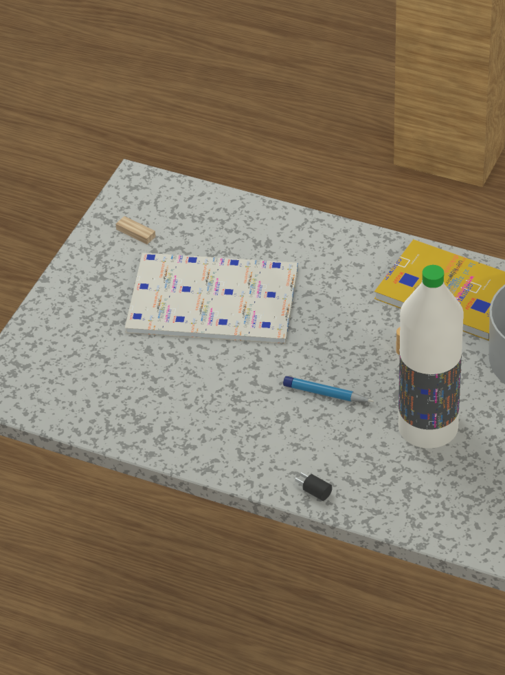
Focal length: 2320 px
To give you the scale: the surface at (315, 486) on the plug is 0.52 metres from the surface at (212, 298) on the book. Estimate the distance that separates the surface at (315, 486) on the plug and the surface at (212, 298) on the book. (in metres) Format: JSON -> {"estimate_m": 0.52}
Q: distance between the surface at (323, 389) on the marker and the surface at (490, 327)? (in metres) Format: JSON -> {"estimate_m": 0.32}
